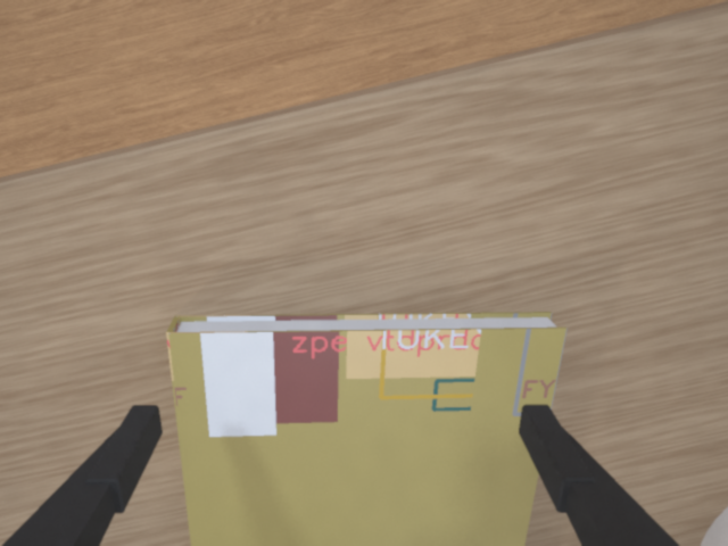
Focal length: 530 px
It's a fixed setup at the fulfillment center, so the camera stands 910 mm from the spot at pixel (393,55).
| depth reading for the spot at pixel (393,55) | 910 mm |
